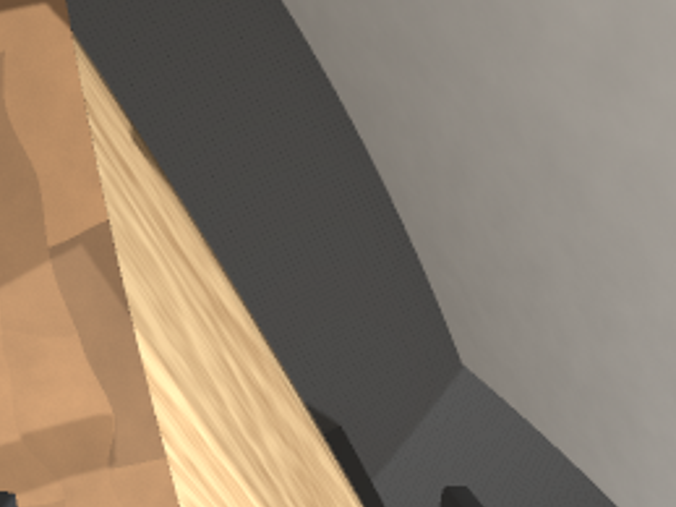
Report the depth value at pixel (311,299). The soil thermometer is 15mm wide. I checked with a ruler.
roughly 1101mm

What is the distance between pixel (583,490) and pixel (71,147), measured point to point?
roughly 1647mm

